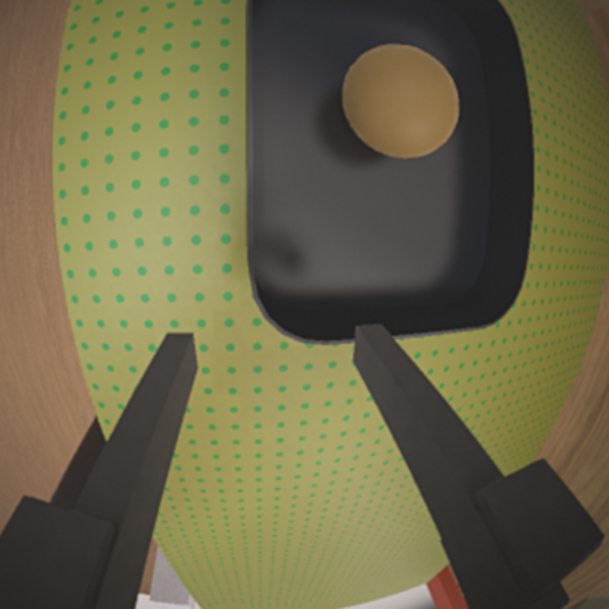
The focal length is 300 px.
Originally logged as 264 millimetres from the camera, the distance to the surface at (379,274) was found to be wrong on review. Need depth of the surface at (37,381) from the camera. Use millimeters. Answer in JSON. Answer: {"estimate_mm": 1081}
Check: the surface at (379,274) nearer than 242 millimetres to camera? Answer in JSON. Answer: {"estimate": true}
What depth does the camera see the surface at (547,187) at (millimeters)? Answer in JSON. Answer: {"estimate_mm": 221}
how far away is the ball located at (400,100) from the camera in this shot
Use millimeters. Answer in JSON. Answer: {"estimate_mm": 113}
